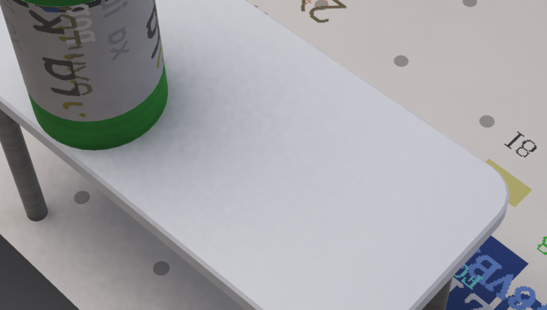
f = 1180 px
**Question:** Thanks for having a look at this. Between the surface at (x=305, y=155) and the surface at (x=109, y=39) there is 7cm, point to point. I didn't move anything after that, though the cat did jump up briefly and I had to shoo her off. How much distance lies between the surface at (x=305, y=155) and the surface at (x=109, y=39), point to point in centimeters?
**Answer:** 7 cm

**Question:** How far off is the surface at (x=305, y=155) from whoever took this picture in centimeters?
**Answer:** 34.6 cm

